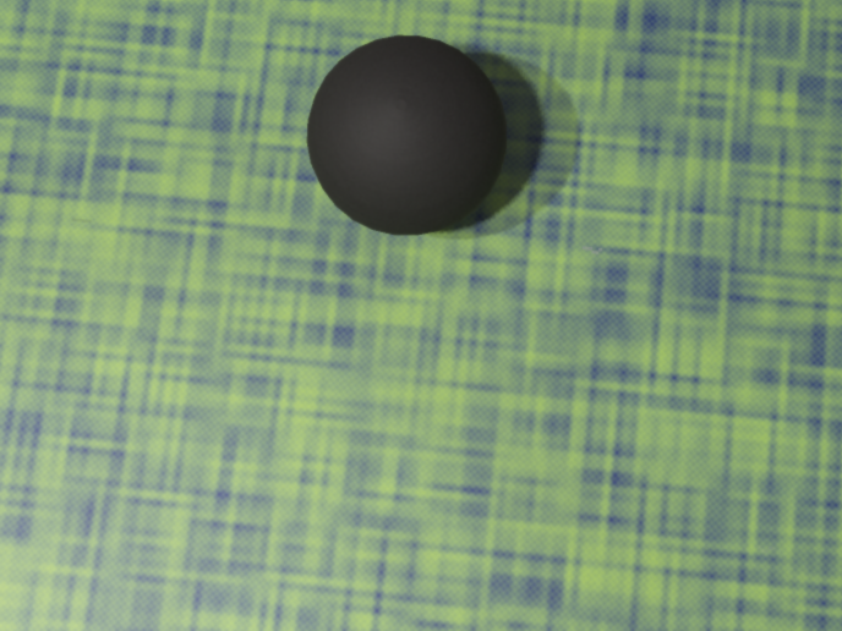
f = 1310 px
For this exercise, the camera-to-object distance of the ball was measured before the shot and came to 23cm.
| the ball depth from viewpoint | 23cm |
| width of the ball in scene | 3.6cm |
